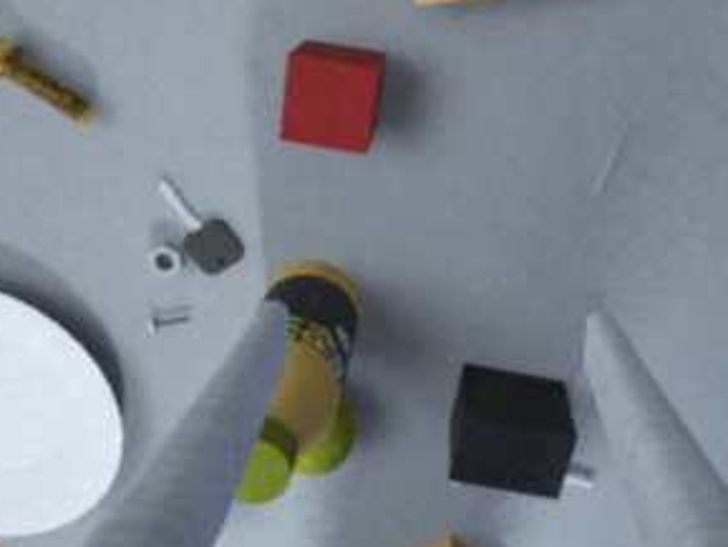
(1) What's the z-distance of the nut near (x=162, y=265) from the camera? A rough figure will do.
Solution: 0.38 meters
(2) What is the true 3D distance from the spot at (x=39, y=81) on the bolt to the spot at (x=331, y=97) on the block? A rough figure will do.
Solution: 0.14 meters
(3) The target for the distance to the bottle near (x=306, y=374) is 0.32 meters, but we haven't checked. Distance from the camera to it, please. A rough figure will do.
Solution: 0.3 meters
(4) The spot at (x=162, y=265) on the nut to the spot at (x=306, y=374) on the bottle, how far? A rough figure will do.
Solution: 0.12 meters
